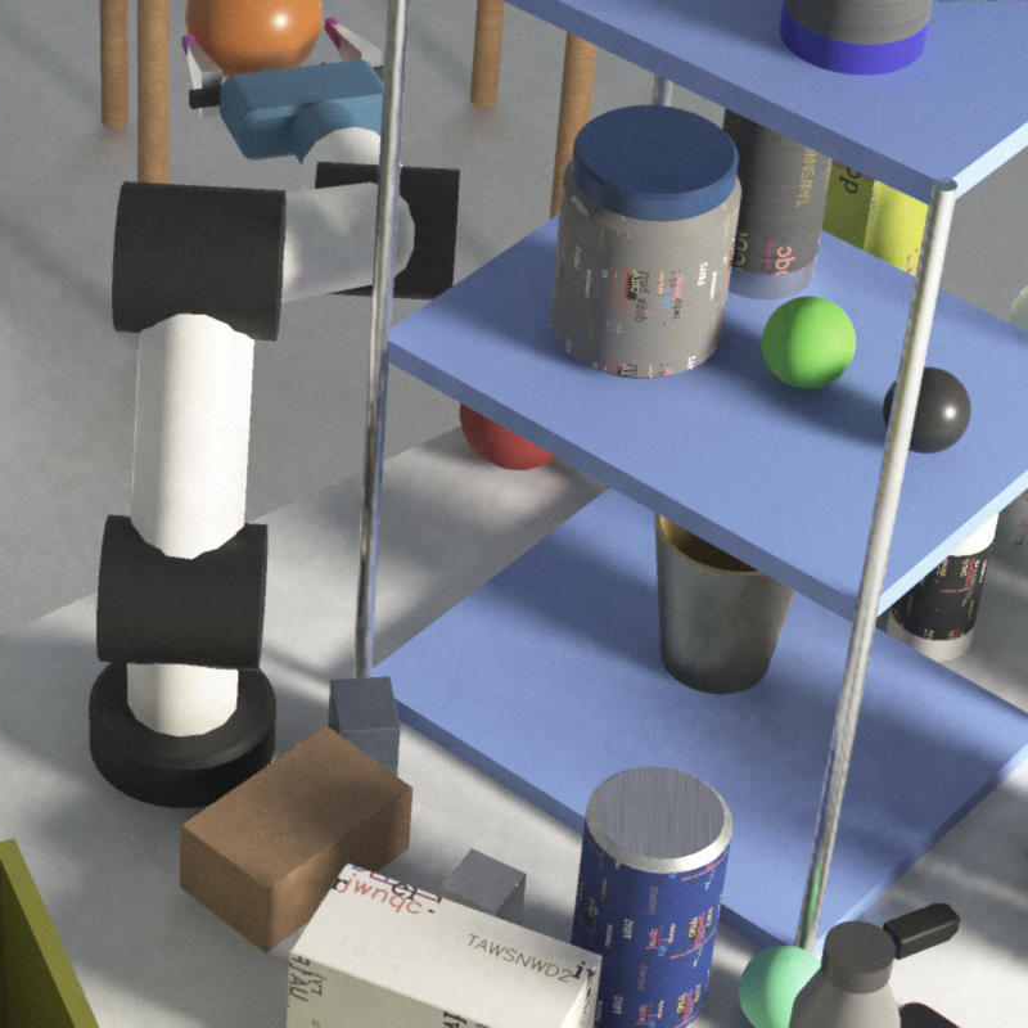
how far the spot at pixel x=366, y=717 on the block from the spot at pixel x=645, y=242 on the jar I get 0.31m.
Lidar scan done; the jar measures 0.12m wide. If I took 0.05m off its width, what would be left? Going by the figure you gave, it's 0.07m.
